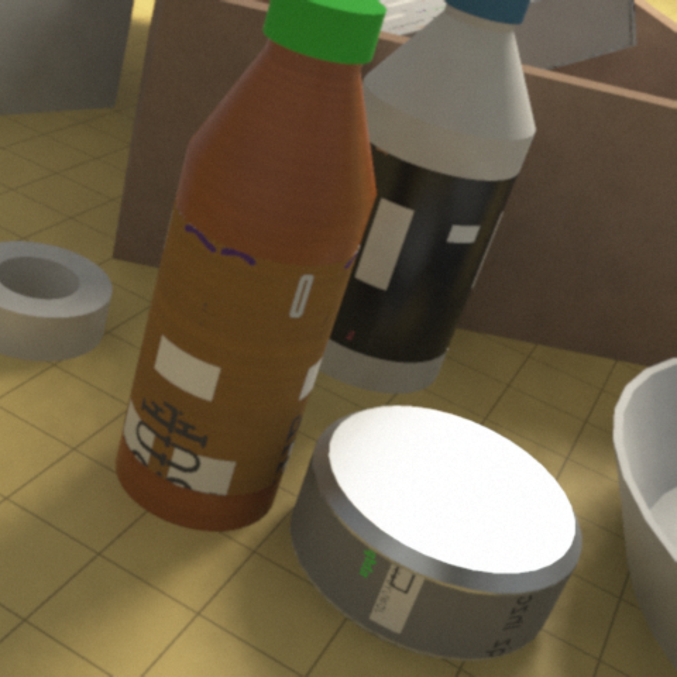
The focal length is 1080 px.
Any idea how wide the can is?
3.2 inches
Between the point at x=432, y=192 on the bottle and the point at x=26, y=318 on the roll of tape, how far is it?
6 inches
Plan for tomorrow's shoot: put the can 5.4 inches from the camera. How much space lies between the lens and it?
12 inches
